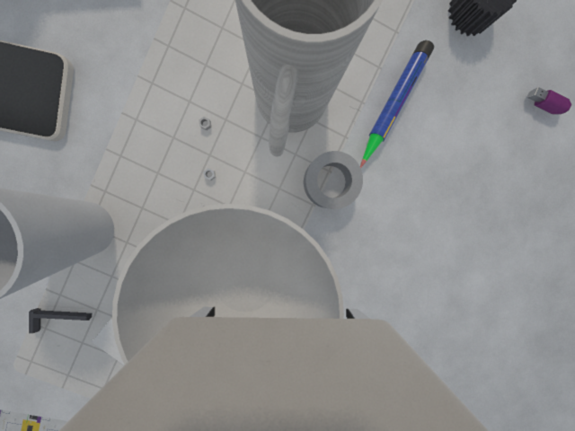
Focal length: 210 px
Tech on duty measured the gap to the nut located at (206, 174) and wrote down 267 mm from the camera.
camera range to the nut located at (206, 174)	267 mm
